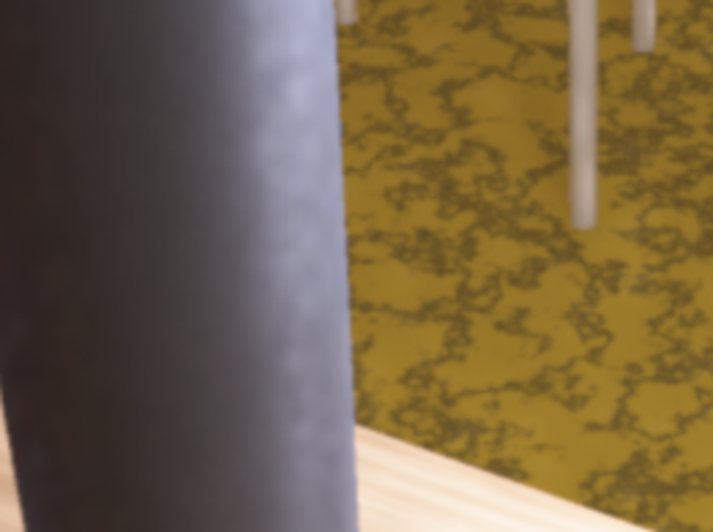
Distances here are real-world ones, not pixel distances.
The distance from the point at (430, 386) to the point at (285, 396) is 164 cm.
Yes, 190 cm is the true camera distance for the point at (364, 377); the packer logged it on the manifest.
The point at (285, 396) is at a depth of 27 cm.
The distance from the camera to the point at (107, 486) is 27 cm.
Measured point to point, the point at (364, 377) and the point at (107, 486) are 163 cm apart.
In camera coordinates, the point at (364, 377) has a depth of 190 cm.
